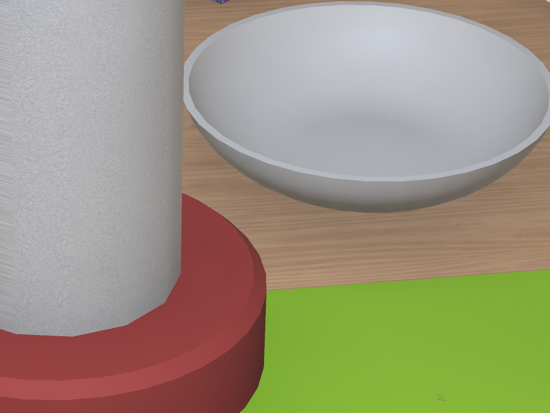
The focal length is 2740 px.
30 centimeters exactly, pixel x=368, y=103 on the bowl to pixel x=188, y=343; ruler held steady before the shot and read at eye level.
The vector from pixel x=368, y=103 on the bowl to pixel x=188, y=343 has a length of 30 centimeters.
